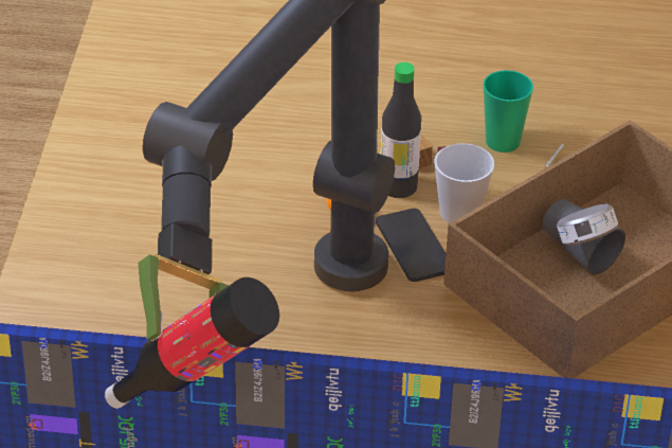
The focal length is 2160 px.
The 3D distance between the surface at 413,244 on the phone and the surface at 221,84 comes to 55 cm.
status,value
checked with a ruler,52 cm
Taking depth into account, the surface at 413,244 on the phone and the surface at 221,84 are 52 cm apart.
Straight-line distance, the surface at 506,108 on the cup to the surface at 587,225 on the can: 32 cm.
